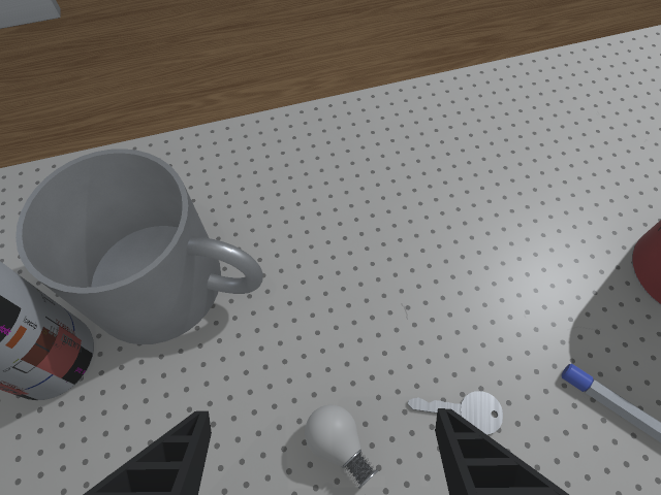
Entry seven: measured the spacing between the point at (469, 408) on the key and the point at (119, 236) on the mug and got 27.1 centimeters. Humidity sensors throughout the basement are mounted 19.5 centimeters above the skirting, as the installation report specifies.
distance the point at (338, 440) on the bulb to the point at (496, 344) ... 12.8 centimeters
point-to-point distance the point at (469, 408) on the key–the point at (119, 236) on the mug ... 27.1 centimeters
